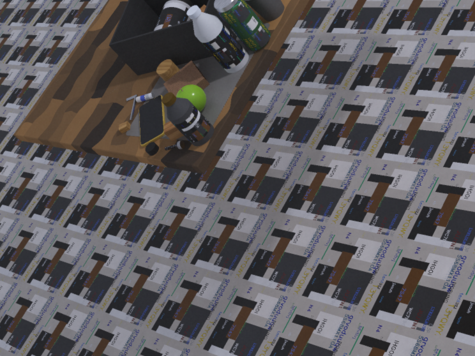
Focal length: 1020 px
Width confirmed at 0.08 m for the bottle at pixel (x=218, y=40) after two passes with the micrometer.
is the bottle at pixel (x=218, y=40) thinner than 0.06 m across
no
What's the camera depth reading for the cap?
~2.94 m
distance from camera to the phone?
~3.05 m
